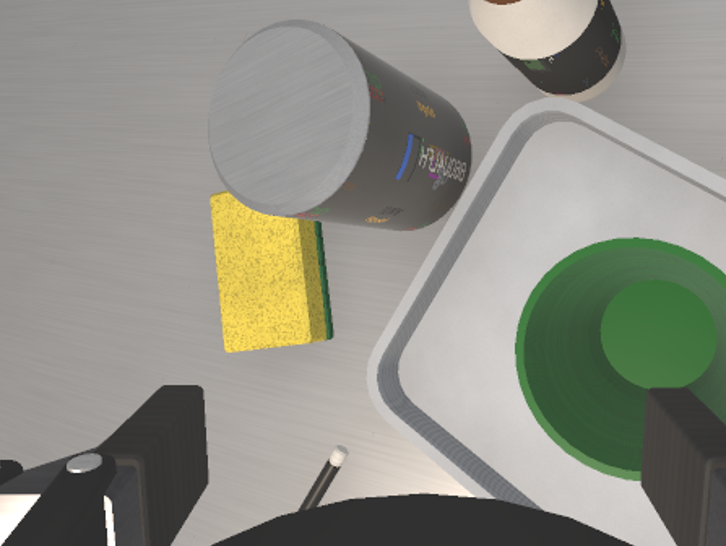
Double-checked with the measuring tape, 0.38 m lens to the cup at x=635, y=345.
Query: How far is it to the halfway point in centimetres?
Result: That comes to 19 cm.
